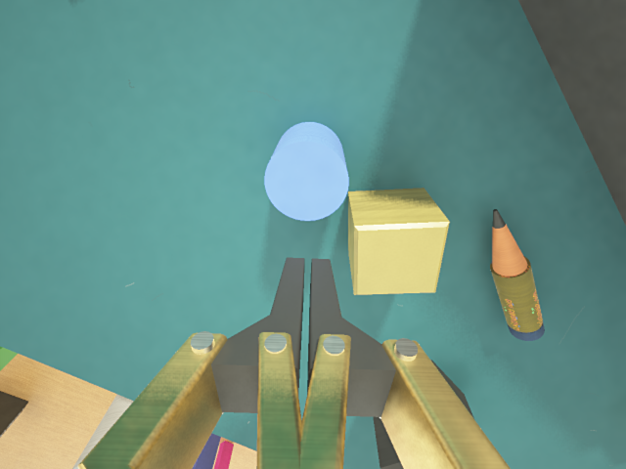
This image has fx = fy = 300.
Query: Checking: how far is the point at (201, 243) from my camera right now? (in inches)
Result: around 6.1 inches
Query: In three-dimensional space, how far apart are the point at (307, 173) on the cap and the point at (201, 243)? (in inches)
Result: around 3.2 inches
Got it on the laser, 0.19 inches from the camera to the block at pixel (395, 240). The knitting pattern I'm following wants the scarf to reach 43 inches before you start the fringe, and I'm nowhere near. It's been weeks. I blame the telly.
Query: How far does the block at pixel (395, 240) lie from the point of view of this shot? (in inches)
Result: I think there's been a mix-up: it looks like 4.3 inches, not 0.19 inches.
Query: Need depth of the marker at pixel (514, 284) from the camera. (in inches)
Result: around 5.6 inches
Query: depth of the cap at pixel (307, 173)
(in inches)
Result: around 3.9 inches
